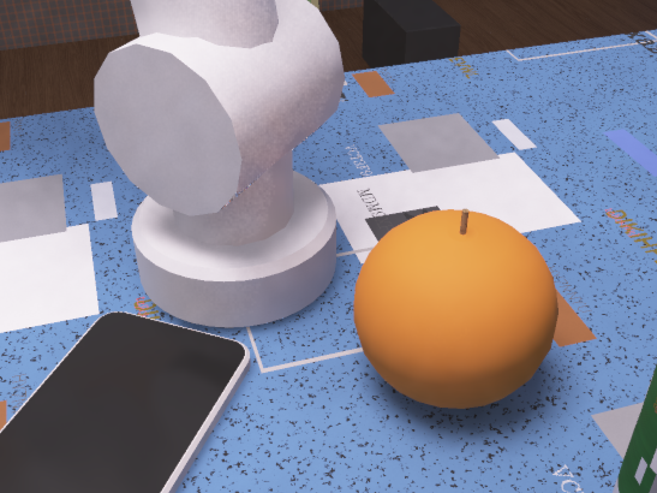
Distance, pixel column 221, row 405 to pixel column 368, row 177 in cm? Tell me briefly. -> Estimated: 20 centimeters.
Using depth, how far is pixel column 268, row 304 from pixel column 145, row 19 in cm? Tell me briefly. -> About 13 centimeters.
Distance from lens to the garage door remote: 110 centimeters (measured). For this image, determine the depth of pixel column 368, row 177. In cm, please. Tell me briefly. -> Roughly 48 centimeters from the viewpoint.
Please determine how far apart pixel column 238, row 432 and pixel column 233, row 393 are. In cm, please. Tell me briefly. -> Close to 2 centimeters.
